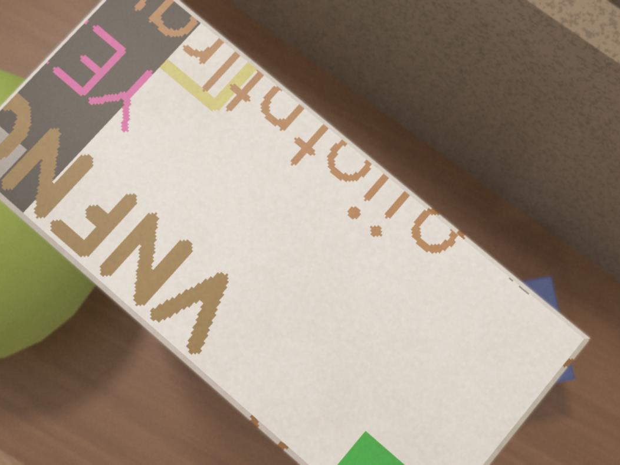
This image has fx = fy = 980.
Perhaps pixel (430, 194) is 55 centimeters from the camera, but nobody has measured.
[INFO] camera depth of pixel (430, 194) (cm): 31.4
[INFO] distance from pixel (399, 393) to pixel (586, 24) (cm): 9.9
